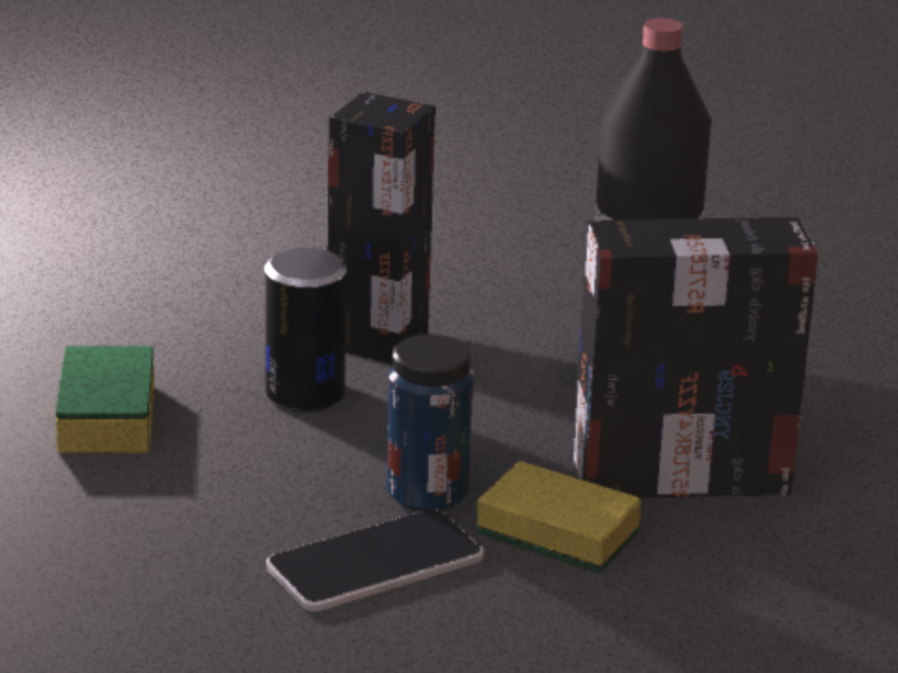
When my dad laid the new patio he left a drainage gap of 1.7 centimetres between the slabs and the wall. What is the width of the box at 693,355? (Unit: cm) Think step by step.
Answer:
Distance ≈ 189.4 cm
Opposite edges: (581, 348), (806, 362)
Apparent size = sqrt((806 - 581)^2 + (362 - 348)^2) = 225 px
Focal length ≈ 2510 px
Physical size = distance * apparent size / focal length = 189.4 * 225 / 2510 = 17.0 cm
